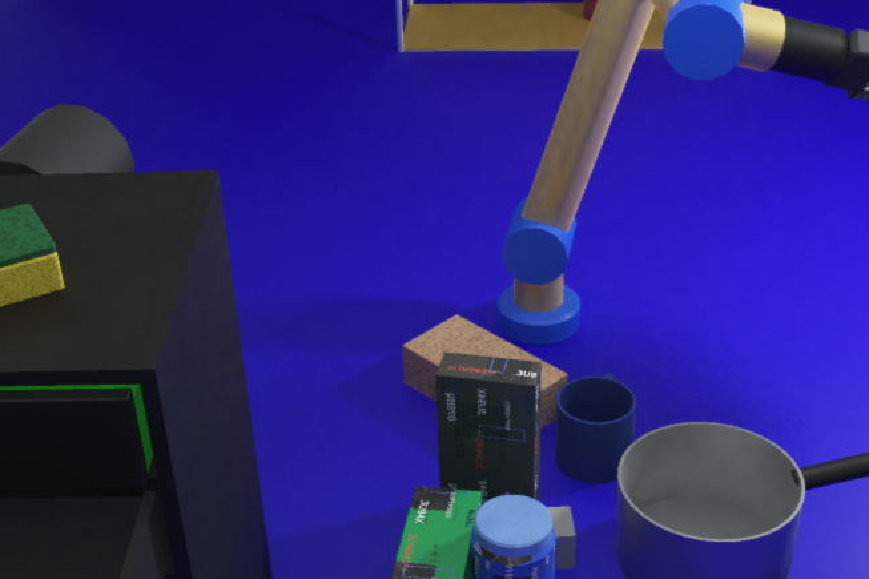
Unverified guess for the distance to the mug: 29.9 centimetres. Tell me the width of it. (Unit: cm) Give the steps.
Distance from the camera ≈ 137.0 cm
Endpoints: (557, 426), (634, 429)
Span in pixels = √((634 − 557)² + (429 − 426)²) = 77 px
Focal length ≈ 1350 px
Actual span = distance from the camera × span in pixels ÷ focal length = 137.0 × 77 ÷ 1350 = 7.8 cm
